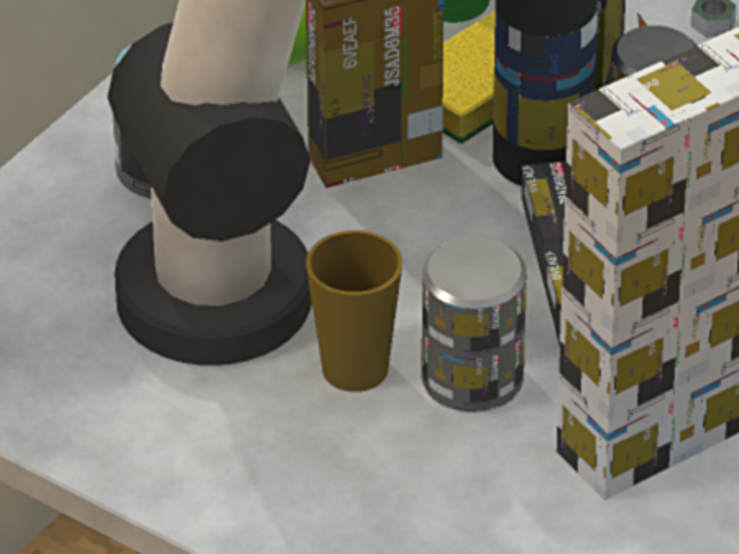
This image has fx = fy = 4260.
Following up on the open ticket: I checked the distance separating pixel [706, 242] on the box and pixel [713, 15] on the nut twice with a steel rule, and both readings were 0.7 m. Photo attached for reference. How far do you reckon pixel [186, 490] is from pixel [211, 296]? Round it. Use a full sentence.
Taking depth into account, pixel [186, 490] and pixel [211, 296] are 0.2 m apart.

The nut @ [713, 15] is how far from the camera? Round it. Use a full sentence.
Seen from the camera, the nut @ [713, 15] lies at a depth of 4.6 m.

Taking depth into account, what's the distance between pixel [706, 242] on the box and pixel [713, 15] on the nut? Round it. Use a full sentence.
A string stretched from pixel [706, 242] on the box to pixel [713, 15] on the nut would measure 0.7 m.

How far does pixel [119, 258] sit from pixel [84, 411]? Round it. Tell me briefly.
Straight-line distance, pixel [84, 411] to pixel [119, 258]: 0.2 m.

